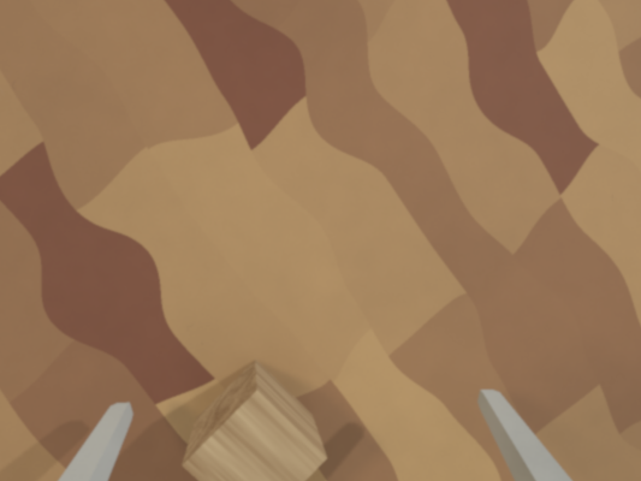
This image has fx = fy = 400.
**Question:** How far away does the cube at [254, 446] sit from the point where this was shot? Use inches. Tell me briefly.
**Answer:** Depth: 4.5 inches.

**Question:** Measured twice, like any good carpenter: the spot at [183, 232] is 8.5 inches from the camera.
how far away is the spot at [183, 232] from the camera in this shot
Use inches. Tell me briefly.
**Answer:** 8.5 inches, as you mentioned.

